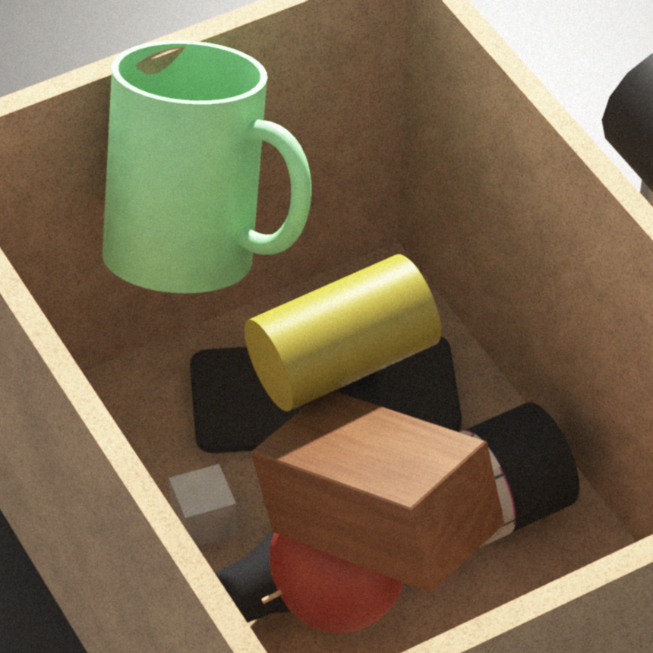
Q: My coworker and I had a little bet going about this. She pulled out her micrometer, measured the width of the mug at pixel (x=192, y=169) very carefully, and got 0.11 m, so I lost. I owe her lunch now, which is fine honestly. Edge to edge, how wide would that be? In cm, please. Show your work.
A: Actual size ~ 11.0 cm (given)
No estimate is needed, so the answer is 11.0 cm.
